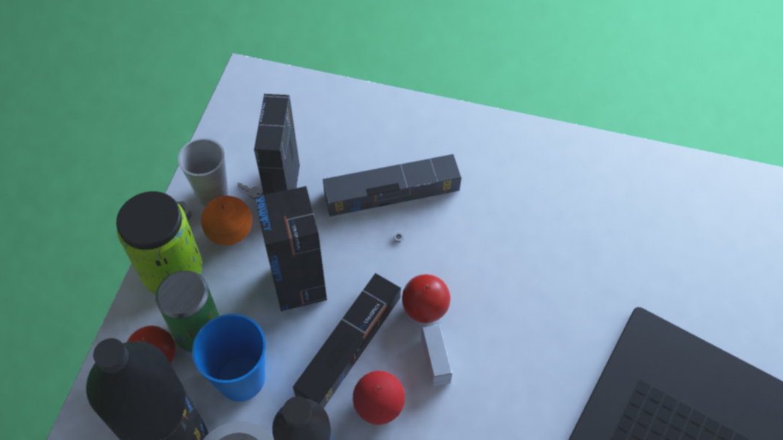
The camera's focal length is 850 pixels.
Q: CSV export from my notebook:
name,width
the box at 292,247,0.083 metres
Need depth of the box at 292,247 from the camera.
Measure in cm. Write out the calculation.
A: Physical span ≈ 8.3 cm (from the question)
Edge pixels: (267, 254), (319, 242)
Span in the image = √((319 - 267)² + (254 - 242)²) = 53 px
Depth = focal length · physical span / span in the image = 850 · 8.3 / 53 = 133.1 cm
